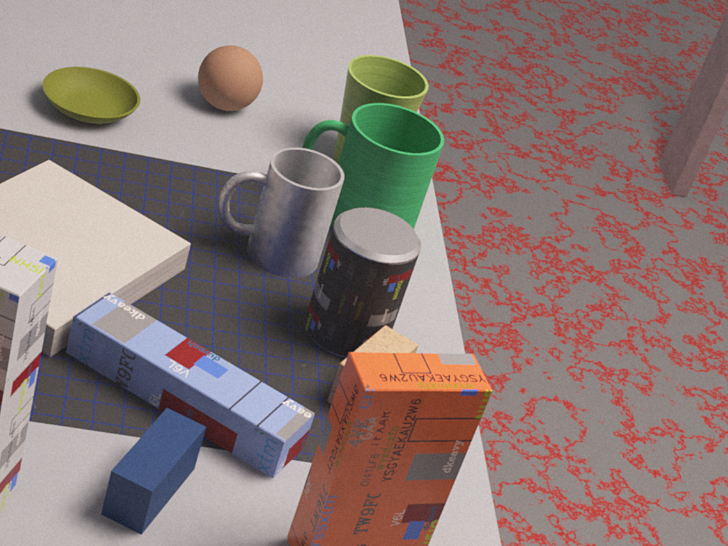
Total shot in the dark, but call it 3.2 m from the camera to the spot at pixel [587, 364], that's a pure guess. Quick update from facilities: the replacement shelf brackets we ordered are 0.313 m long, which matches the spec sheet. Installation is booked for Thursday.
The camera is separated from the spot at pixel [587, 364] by 2.638 m.
